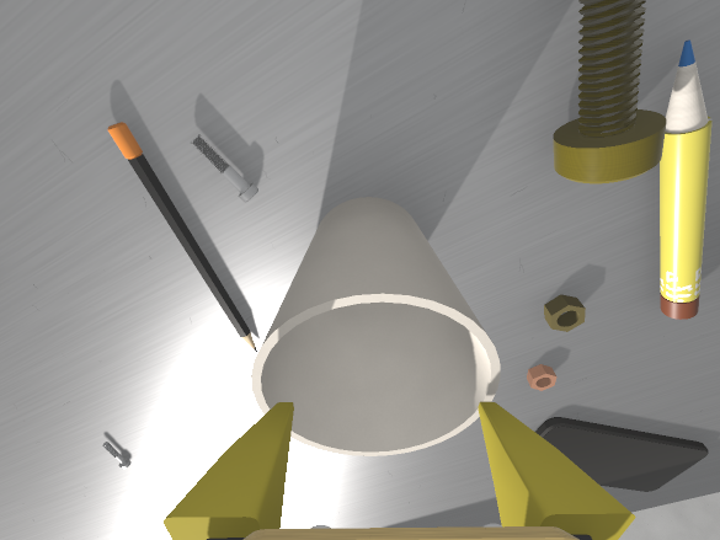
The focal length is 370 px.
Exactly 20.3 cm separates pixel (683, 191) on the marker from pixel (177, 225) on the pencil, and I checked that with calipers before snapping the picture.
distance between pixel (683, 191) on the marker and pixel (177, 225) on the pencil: 20.3 cm
